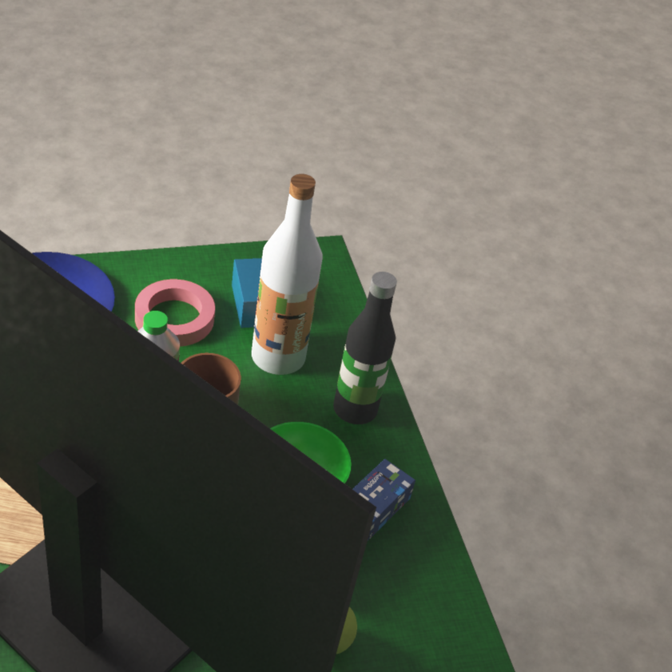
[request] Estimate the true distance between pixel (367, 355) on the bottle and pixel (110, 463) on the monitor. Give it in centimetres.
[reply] about 48.1 cm
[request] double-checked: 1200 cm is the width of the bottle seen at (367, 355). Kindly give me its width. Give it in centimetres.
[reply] Roughly 5.8 cm. The 1200 cm figure must have the wrong number or unit.
